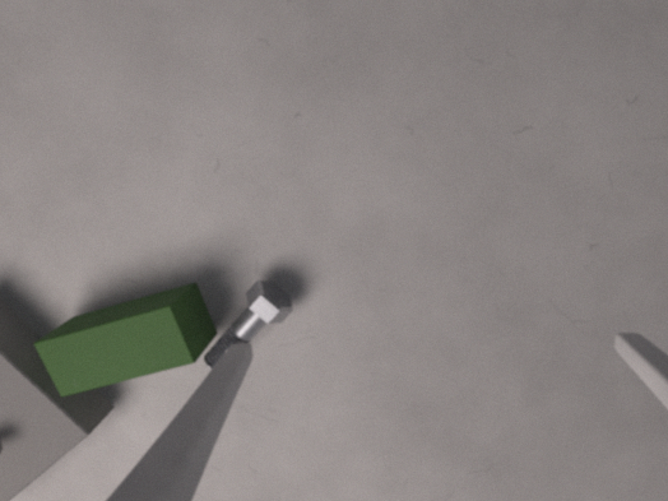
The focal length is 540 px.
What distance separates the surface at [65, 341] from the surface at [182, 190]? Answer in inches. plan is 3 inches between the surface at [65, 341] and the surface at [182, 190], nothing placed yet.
Approximately 3.3 inches
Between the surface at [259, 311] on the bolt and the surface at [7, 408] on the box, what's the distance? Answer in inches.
Approximately 5.3 inches
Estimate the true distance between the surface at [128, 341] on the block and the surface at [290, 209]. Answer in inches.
Approximately 3.6 inches
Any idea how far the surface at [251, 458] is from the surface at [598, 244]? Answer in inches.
Approximately 8 inches
